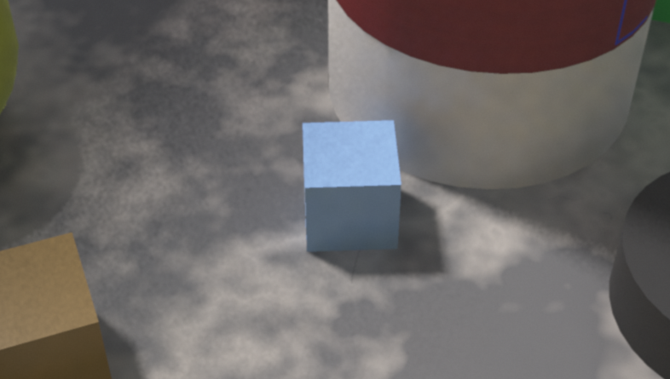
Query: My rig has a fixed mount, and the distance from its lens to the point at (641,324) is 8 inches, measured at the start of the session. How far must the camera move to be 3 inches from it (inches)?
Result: 5 inches
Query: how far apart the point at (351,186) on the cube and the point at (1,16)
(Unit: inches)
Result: 3 inches
